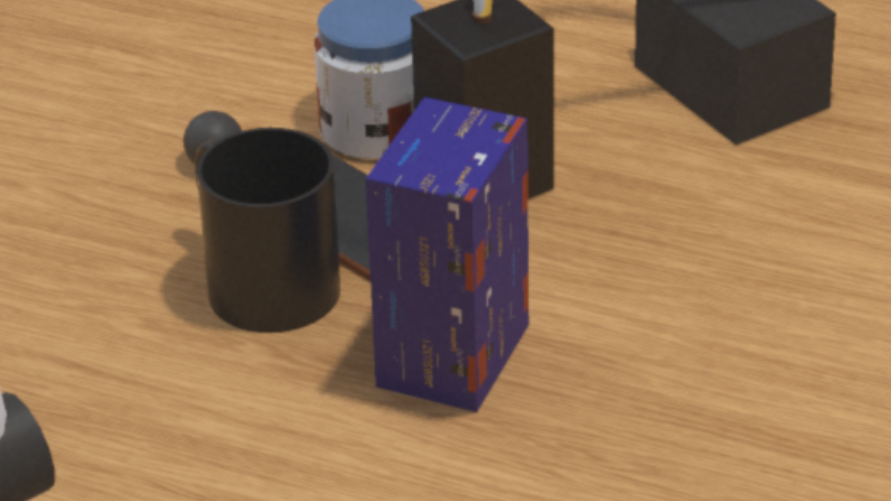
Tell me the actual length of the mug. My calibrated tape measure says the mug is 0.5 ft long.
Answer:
0.5 ft.
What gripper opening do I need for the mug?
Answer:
Roughly 0.3 ft.
